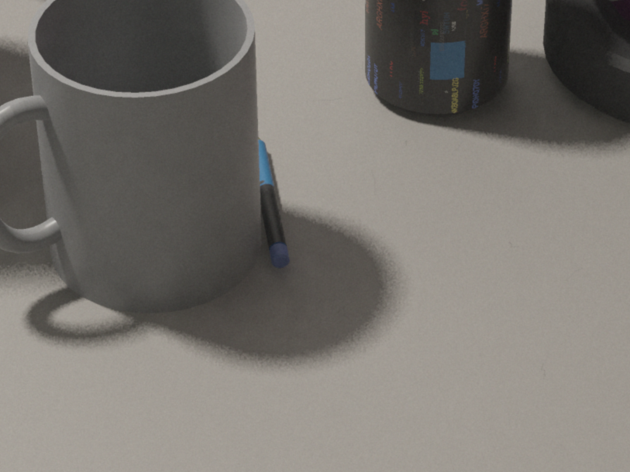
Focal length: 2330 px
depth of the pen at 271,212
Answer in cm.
100.9
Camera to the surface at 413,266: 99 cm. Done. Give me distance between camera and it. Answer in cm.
99
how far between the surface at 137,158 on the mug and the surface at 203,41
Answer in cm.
8.5
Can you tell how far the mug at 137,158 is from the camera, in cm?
91.6
